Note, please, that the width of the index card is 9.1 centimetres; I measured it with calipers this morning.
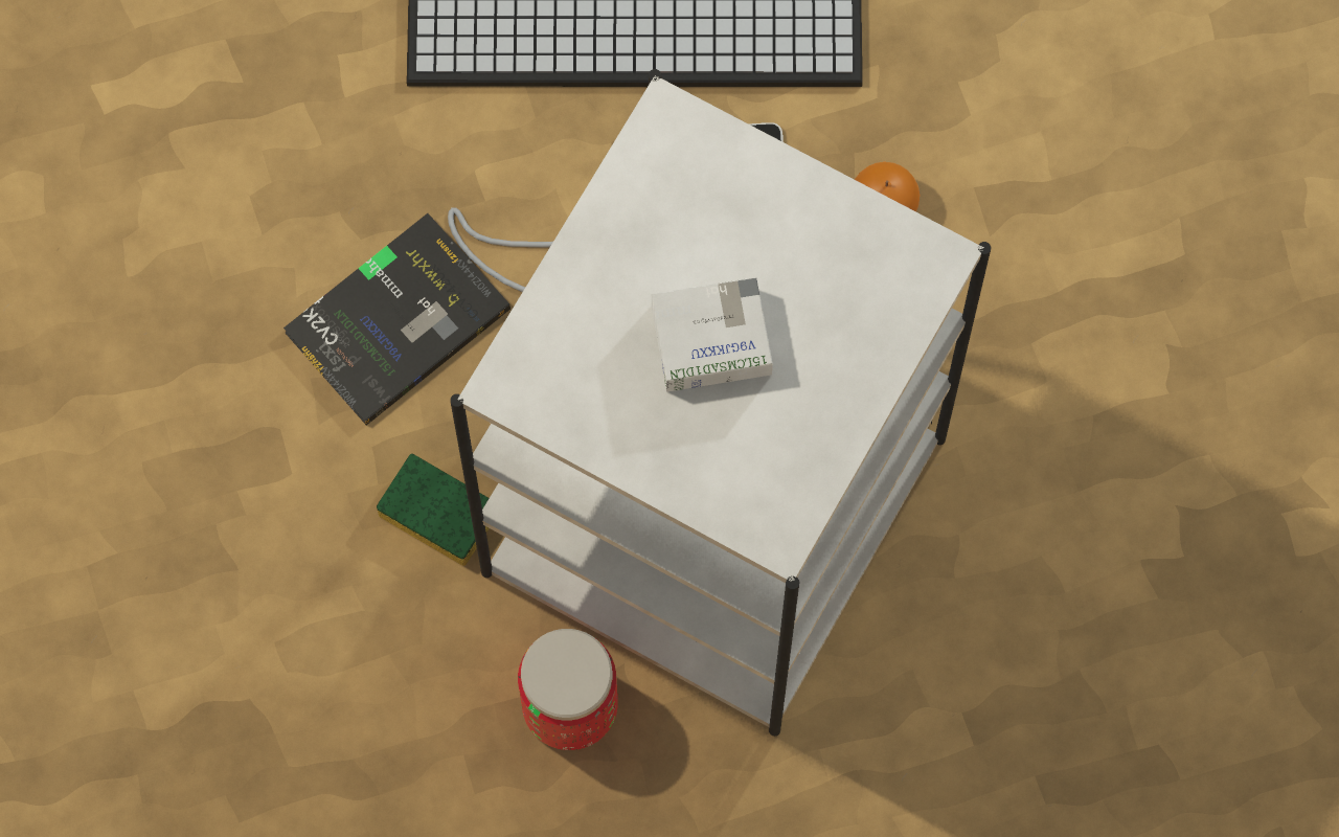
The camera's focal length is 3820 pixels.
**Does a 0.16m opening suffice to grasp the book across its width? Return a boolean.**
True

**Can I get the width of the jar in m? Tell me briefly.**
Around 0.08m across.

